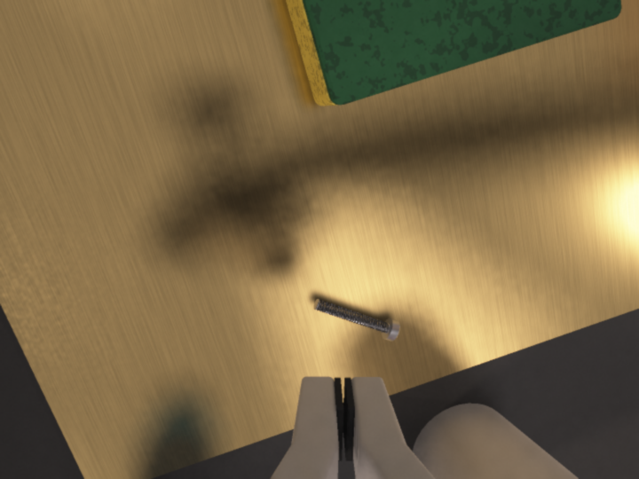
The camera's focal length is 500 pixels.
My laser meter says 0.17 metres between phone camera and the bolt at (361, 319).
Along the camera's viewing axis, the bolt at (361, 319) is 0.17 metres out.
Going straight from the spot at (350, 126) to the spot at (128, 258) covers 0.081 metres.
